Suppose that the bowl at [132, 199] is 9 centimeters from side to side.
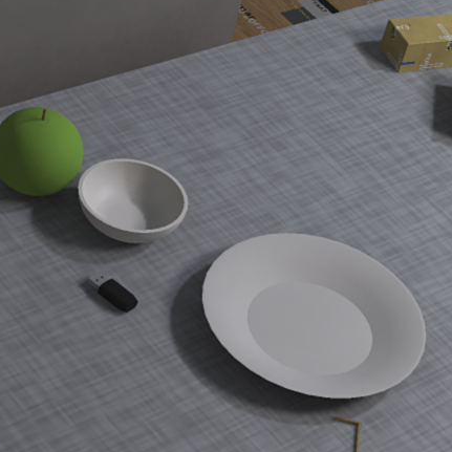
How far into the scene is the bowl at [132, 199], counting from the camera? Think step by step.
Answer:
Real span: about 9.0 cm, as given
Endpoints: (80, 200), (187, 200)
Span in the image = 187 - 80 = 107 px
Focal length: about 1680 px
Depth = focal length * real span / span in the image = 1680 * 9.0 / 107 = 141.3 cm
